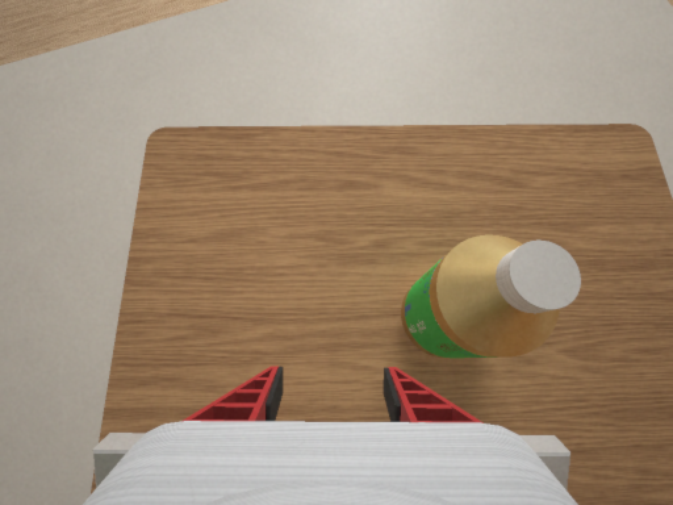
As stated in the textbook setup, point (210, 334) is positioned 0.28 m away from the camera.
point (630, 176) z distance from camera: 0.329 m
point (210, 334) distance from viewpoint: 0.28 m
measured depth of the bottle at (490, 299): 0.167 m
